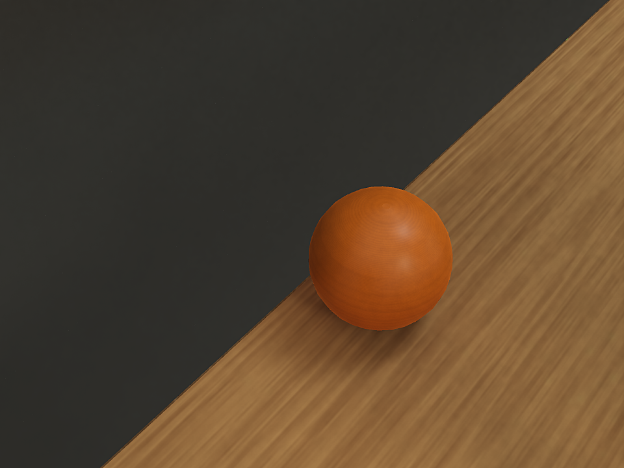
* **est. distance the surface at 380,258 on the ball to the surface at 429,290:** 2.8cm
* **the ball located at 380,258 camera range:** 34.9cm
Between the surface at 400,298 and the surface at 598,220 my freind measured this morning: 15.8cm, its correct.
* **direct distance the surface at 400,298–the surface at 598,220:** 15.8cm
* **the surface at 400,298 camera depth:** 35.4cm
